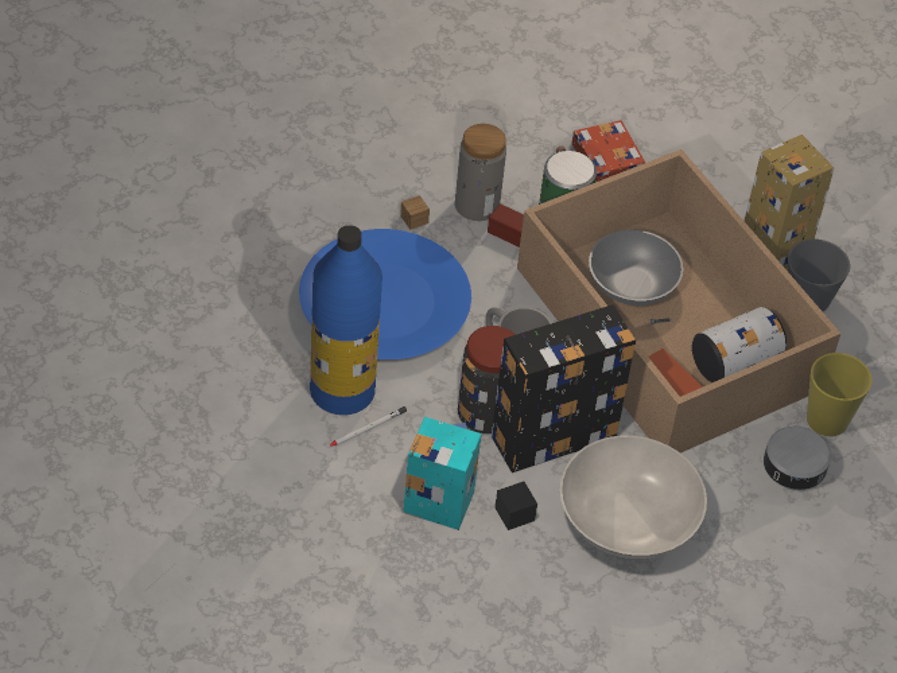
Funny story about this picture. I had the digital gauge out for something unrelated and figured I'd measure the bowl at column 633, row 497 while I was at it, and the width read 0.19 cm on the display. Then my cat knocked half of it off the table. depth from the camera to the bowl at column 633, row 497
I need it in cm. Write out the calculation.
0.19 cm can't be right, so I'll go by the picture.
Physical size ≈ 18.7 cm
Edges: (560, 497), (706, 497)
Apparent size = 706 − 560 = 146 px
Focal length ≈ 2280 px
Distance = focal length × physical size / apparent size = 2280 × 18.7 / 146 = 292.0 cm
